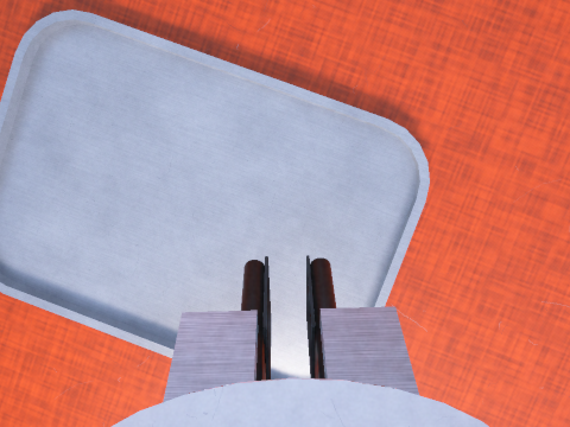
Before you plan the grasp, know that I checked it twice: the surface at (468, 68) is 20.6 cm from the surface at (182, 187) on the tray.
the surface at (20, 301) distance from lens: 39.9 cm.
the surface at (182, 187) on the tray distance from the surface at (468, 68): 20.6 cm.
